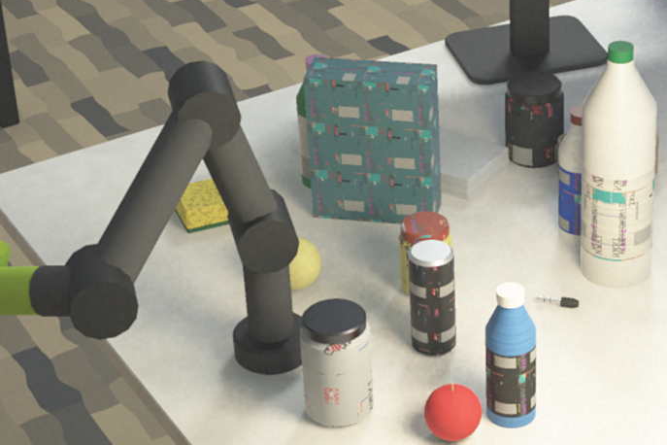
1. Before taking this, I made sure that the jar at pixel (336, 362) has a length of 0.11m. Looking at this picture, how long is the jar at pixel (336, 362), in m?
0.11m.
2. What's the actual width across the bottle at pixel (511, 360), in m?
Roughly 0.04m.
